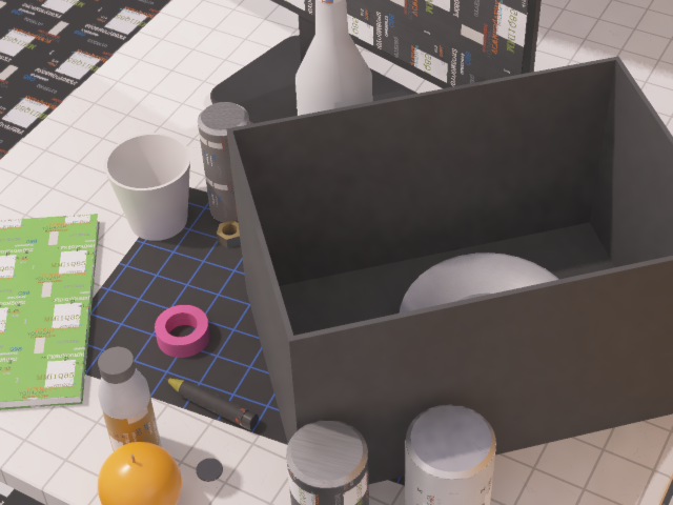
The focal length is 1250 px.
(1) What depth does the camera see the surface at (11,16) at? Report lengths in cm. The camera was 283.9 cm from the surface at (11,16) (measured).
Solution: 283.9 cm
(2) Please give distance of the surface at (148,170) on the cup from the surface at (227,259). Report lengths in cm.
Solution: roughly 13.6 cm
